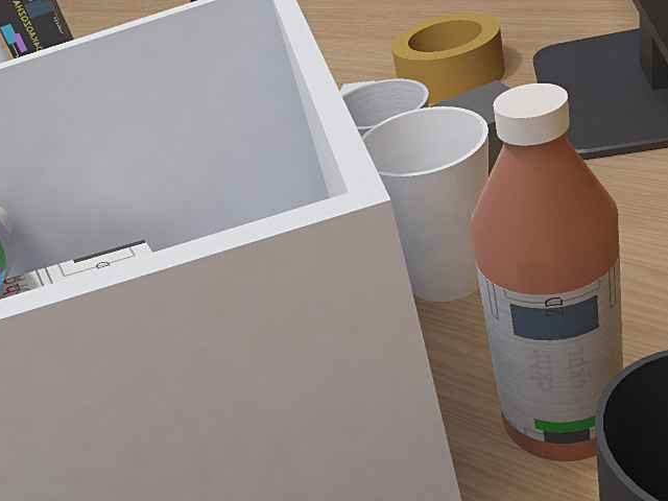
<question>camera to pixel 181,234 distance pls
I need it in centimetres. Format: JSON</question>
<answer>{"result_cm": 57.7}</answer>
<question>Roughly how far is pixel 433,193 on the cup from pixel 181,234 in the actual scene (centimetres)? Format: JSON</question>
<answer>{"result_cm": 20.8}</answer>
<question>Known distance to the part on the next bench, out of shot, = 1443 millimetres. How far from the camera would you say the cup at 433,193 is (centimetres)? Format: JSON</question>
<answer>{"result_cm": 47.3}</answer>
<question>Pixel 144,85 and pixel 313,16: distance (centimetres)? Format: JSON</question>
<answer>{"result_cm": 62.8}</answer>
